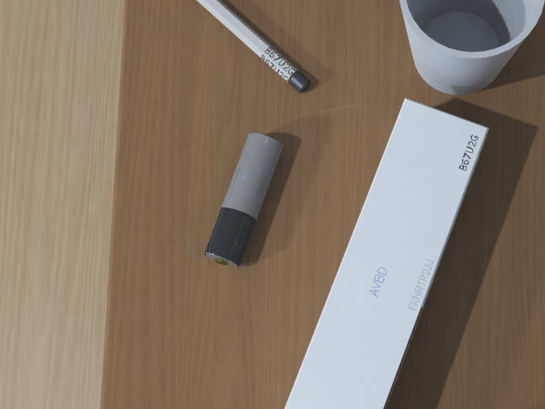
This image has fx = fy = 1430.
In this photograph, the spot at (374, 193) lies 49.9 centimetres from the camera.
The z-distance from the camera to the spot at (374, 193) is 49.9 centimetres.
